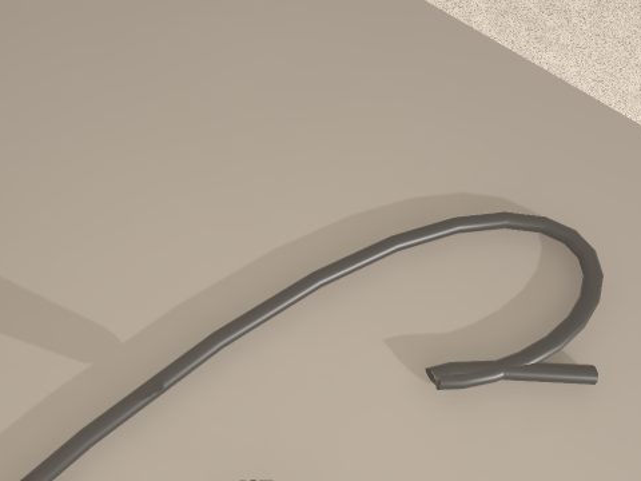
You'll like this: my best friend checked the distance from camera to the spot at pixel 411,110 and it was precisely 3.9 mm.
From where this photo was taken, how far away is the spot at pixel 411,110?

That 3.9 mm doesn't fit this picture. I'd estimate 181 mm.

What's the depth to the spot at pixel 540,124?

Around 182 mm

